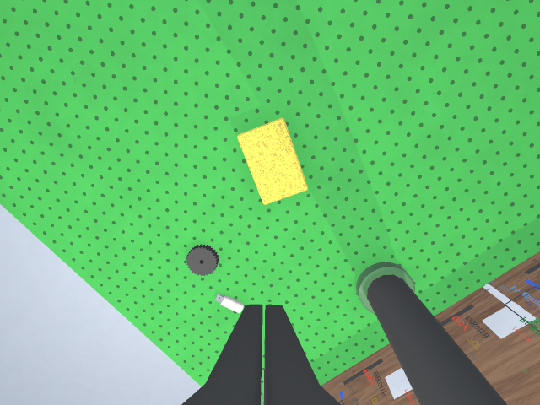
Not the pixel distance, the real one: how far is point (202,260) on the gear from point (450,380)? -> ~34.3 cm
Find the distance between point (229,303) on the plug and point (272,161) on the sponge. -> ~25.7 cm
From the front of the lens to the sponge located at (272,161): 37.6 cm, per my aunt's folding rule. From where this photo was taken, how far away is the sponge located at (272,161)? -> 37.6 cm
